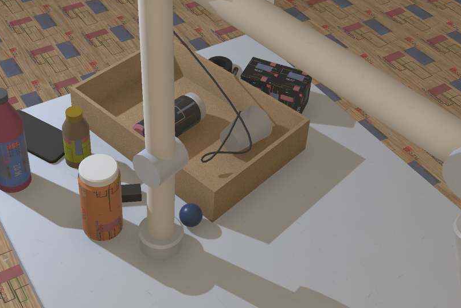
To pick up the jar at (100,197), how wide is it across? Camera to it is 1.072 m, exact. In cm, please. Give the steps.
Depth ≈ 107.2 cm (as stated)
Opposite edges: (80, 198), (121, 196)
Apparent span = √((121 - 80)² + (198 - 196)²) = 41 px
Focal length ≈ 710 px
Real span = depth × apparent span / focal length = 107.2 × 41 / 710 = 6.2 cm
